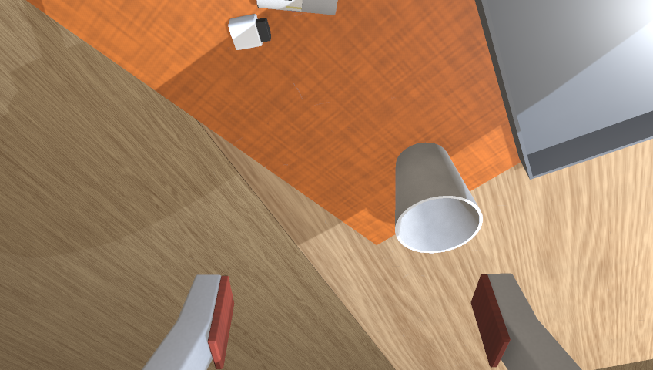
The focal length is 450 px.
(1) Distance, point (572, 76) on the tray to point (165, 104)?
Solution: It comes to 1.07 m.
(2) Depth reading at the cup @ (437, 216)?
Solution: It's 0.484 m away.
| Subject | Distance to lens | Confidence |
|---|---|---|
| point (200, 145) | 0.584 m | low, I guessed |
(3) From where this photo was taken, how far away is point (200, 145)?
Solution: Its depth is about 1.347 m.
